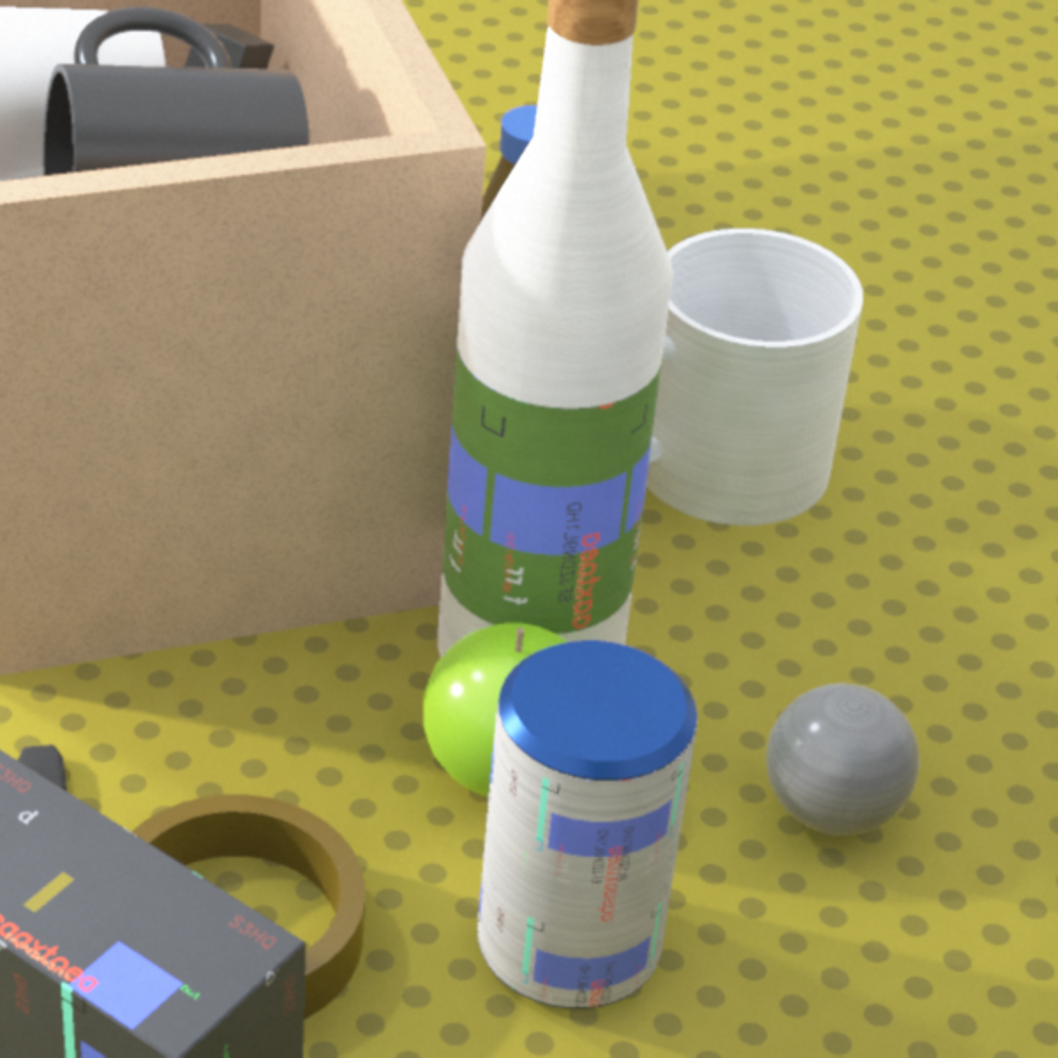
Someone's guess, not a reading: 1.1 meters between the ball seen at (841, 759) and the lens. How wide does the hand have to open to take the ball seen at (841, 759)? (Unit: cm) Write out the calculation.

Depth ≈ 95.0 cm
Edges: (789, 706), (896, 813)
Span in pixels = √((896 − 789)² + (813 − 706)²) = 151 px
Focal length ≈ 2570 px
True span = depth × span in pixels ÷ focal length = 95.0 × 151 ÷ 2570 = 5.6 cm
